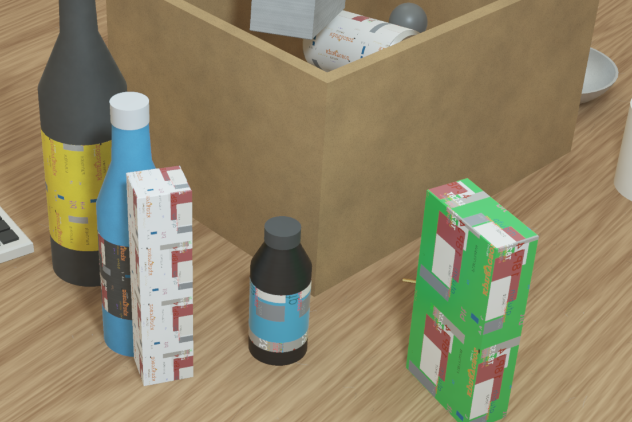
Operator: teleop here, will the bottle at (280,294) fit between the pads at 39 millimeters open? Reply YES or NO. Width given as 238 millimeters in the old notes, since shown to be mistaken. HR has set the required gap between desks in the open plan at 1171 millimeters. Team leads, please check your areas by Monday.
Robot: NO.
